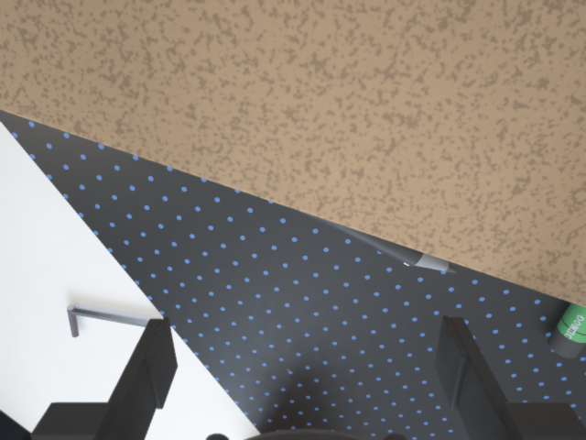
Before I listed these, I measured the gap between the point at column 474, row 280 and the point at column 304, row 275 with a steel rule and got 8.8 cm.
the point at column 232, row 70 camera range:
8.5 cm
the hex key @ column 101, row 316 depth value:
25.2 cm
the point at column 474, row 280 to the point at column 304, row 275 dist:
8.8 cm
